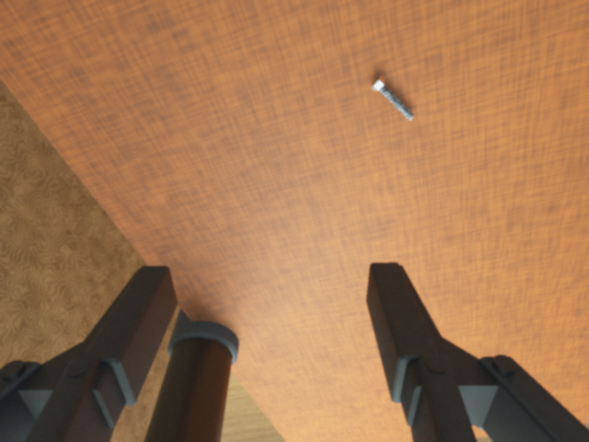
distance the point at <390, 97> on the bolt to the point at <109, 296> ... 59.2 cm.
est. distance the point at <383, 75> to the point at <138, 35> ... 17.8 cm.
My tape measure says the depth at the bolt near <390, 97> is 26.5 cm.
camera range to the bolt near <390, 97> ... 26.5 cm.
